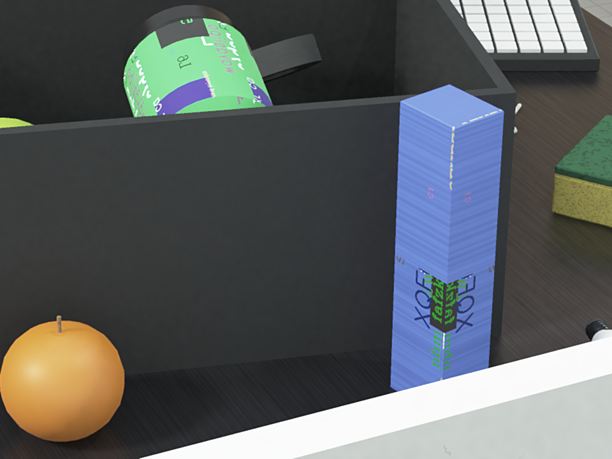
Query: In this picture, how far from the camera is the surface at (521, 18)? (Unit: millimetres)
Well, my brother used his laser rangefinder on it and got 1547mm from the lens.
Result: 1547
